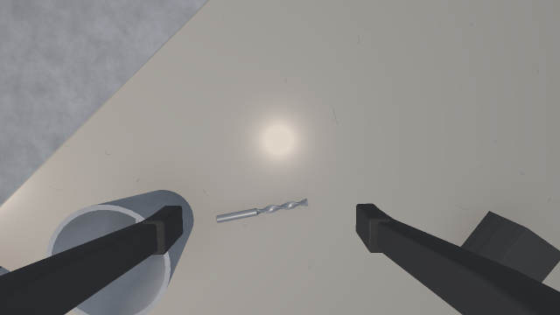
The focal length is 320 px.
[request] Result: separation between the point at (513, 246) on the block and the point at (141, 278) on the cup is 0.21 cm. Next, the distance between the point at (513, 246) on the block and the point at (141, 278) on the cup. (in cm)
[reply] I think there's been a mix-up: it looks like 26.3 cm, not 0.21 cm.
